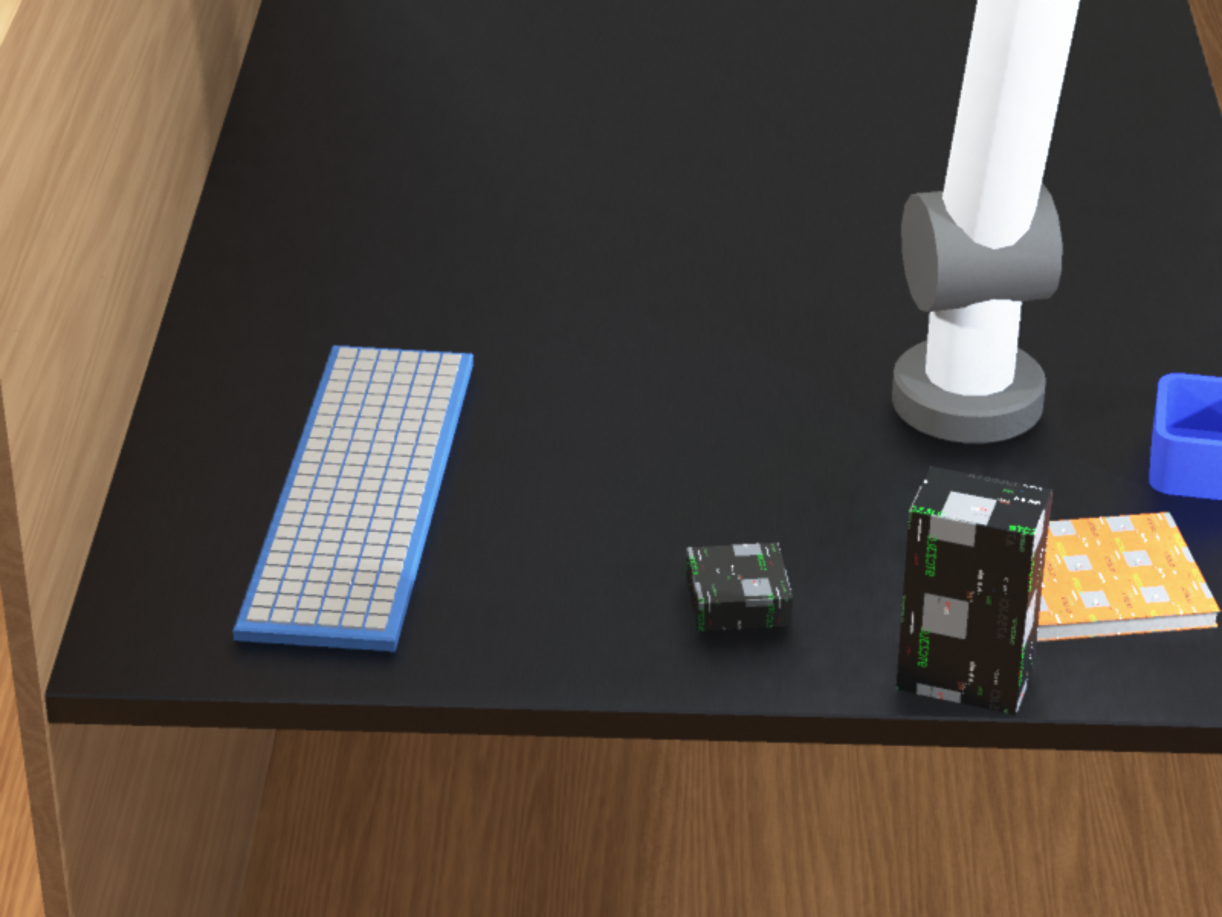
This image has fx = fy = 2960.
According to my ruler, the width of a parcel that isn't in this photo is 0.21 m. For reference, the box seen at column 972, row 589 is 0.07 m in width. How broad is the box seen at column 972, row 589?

0.07 m.

